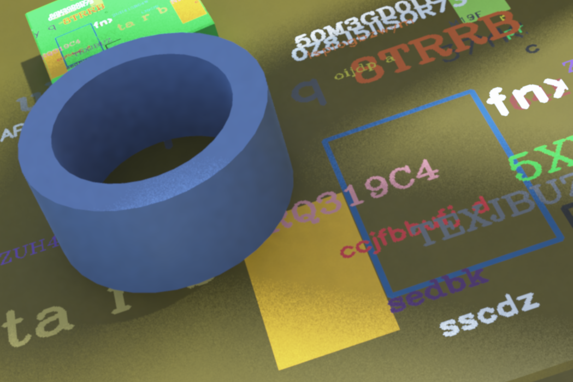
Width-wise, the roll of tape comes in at 3.9 inches.
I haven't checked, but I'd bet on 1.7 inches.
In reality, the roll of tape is 3.9 inches wide.
